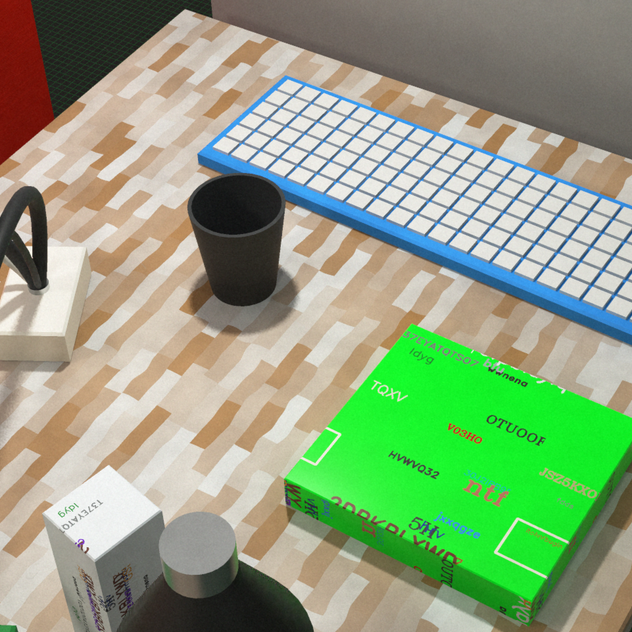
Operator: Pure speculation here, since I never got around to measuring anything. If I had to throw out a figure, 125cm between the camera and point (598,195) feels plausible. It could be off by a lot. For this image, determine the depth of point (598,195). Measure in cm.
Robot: Point (598,195) has a depth from the camera of 114.5cm.
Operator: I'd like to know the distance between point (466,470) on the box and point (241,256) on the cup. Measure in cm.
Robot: Between point (466,470) on the box and point (241,256) on the cup, the distance is 23.5cm.
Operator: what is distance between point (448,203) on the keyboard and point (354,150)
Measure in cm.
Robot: Going straight from point (448,203) on the keyboard to point (354,150) covers 10.1cm.
